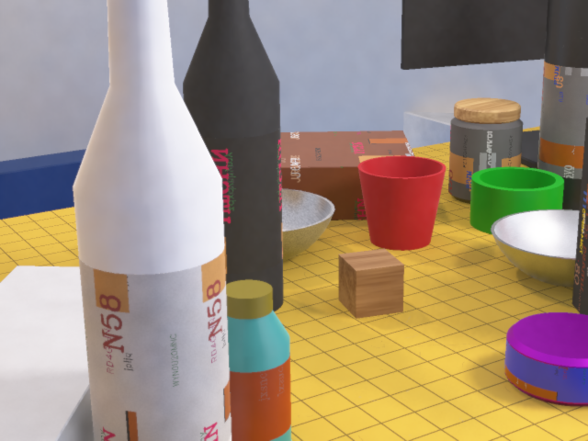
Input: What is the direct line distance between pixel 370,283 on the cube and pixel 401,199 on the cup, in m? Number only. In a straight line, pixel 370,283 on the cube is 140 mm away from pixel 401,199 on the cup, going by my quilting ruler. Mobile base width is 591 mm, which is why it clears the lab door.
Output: 0.14
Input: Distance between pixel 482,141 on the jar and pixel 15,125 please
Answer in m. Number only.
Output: 2.379
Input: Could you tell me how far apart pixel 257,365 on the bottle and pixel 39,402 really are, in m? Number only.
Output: 0.112
